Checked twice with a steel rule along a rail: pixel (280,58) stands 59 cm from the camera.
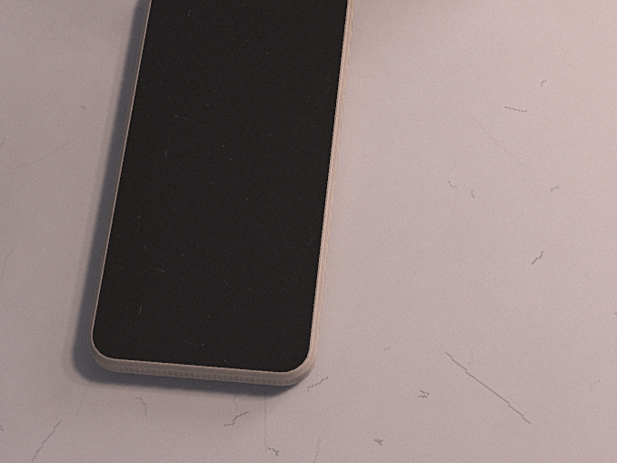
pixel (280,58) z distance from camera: 59 cm
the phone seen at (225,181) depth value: 57 cm
